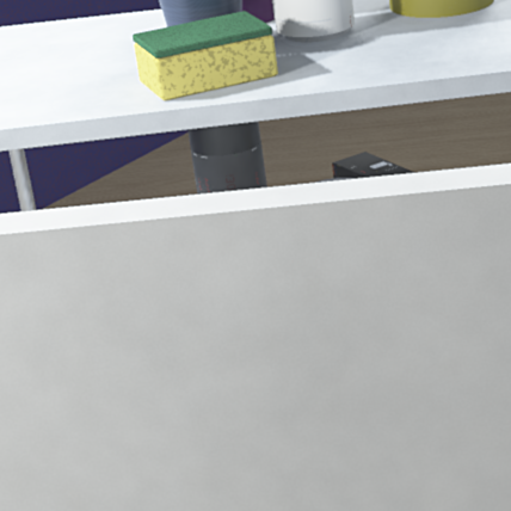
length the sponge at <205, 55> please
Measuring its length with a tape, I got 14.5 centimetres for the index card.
10.2 centimetres
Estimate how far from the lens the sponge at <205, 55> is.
102.7 centimetres
